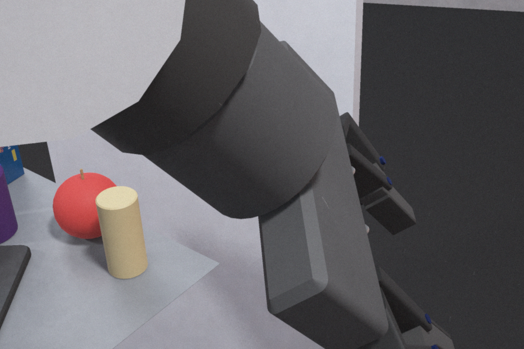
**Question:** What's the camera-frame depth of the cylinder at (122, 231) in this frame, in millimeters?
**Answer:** 574 millimeters.

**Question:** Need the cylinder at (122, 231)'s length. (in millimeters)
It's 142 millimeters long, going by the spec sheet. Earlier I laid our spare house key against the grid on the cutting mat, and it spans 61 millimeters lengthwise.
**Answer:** 142 millimeters.

